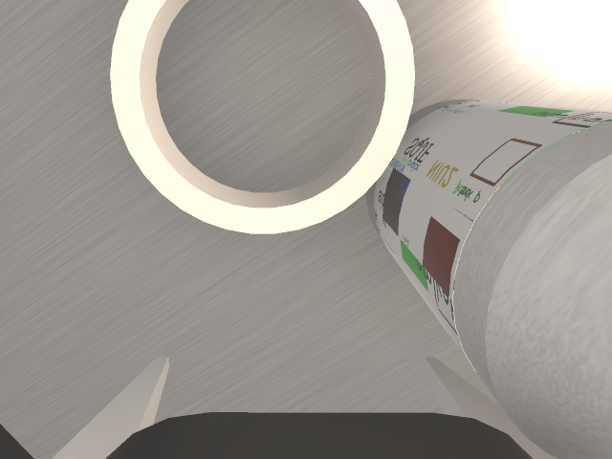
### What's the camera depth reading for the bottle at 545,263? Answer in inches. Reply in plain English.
In camera coordinates, the bottle at 545,263 has a depth of 3.2 inches.

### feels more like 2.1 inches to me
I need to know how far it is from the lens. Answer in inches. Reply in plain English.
In camera coordinates, the bottle at 545,263 has a depth of 3.2 inches.

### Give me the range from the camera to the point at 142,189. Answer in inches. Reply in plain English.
The point at 142,189 has a depth from the camera of 7.3 inches.

